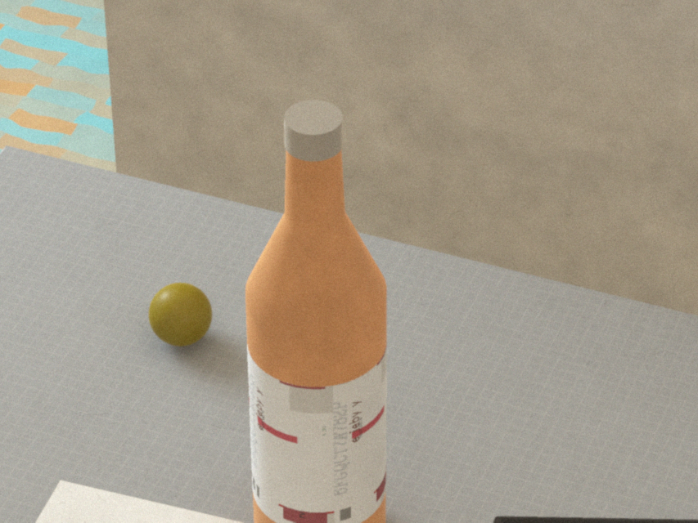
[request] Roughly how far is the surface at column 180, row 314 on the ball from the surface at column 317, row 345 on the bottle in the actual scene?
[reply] 0.9 feet
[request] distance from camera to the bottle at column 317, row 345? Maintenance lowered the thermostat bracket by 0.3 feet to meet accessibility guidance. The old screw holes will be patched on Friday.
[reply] 4.8 feet
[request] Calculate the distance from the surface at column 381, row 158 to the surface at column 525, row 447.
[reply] 1.3 feet
